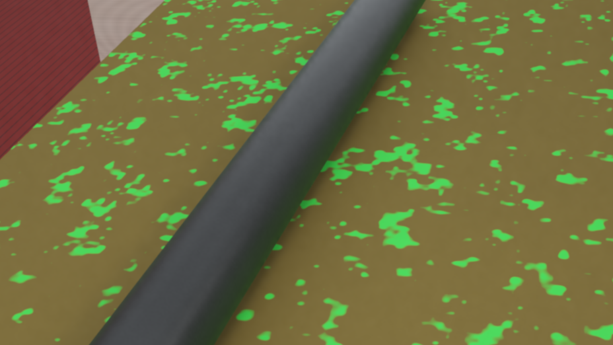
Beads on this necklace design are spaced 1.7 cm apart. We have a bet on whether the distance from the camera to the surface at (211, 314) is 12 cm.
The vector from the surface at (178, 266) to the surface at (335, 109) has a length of 10 cm.
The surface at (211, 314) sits 23.9 cm from the camera.
